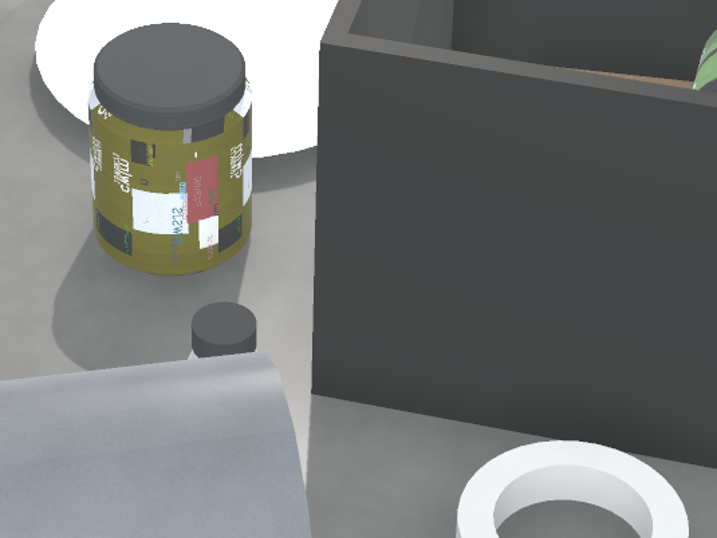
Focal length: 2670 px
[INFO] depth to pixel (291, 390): 137.1 centimeters
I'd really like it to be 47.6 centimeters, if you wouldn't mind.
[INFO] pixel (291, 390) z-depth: 137.1 centimeters
